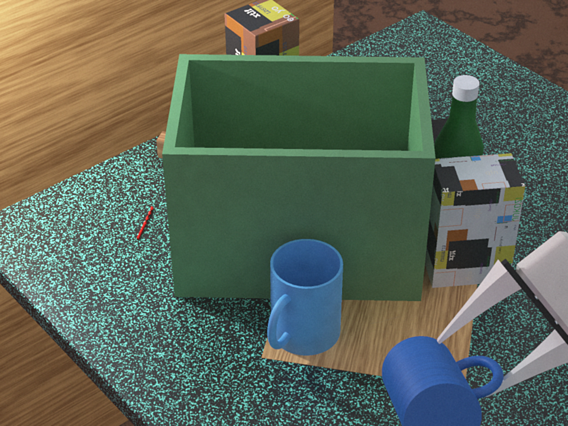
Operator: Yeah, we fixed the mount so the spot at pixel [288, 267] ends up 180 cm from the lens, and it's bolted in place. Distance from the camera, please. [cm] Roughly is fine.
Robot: 180 cm
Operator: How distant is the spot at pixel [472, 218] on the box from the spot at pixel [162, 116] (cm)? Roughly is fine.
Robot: approx. 101 cm
